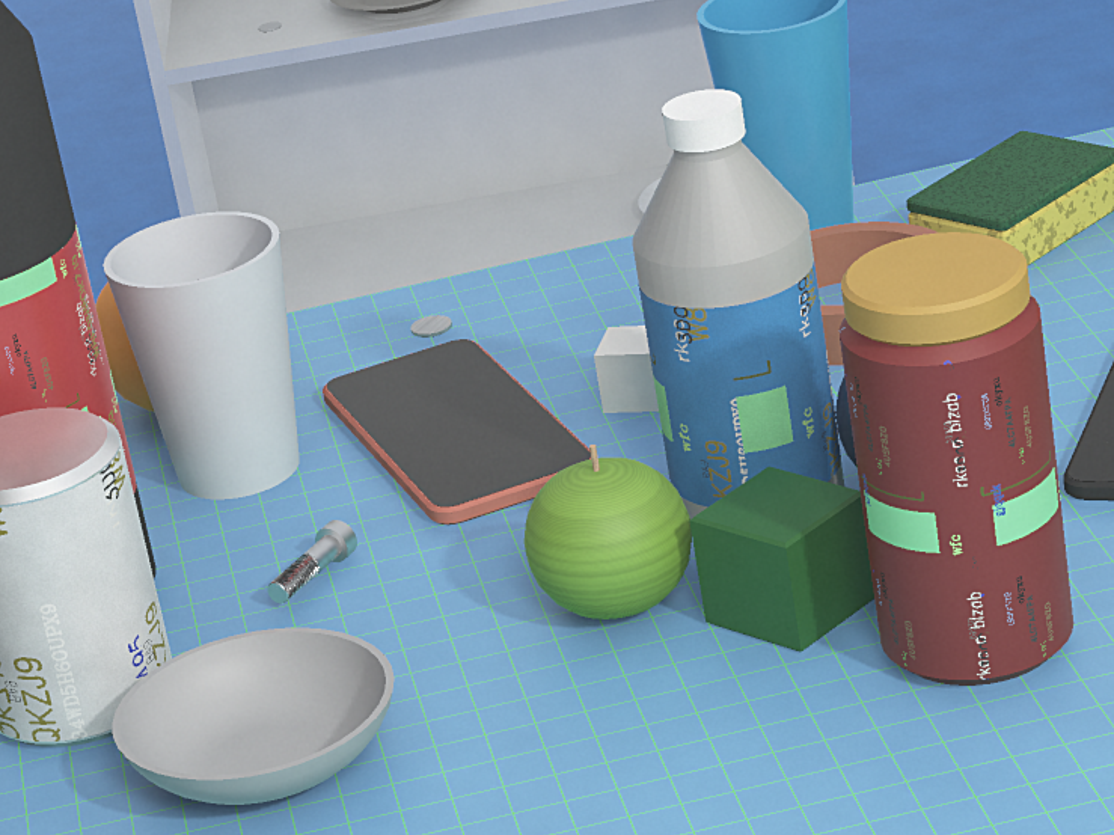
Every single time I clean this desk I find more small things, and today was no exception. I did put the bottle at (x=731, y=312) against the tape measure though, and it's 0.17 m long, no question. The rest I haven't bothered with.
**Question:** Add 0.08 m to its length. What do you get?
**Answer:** 0.25 m

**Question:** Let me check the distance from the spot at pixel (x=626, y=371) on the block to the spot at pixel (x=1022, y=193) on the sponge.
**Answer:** approximately 0.24 m

